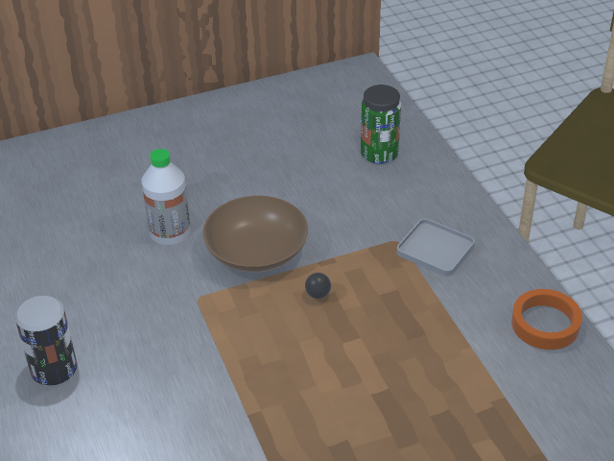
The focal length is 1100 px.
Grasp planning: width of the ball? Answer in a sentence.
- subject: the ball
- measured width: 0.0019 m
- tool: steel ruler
It looks closer to 0.04 m, so I'd double-check that 0.0019 m.
